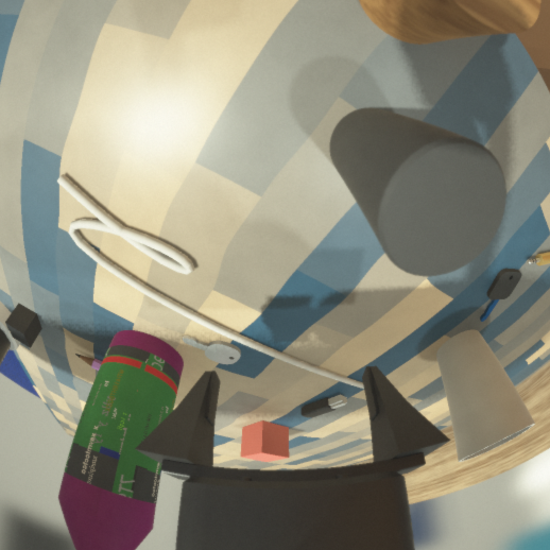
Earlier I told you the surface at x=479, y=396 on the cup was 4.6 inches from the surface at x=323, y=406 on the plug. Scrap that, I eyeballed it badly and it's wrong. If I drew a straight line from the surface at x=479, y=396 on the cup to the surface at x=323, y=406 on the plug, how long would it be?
5.8 inches
